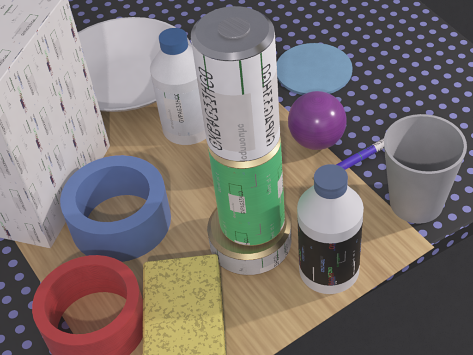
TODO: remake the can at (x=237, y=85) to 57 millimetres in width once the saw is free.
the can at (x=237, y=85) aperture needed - 64 millimetres.
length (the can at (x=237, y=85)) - 132 millimetres.
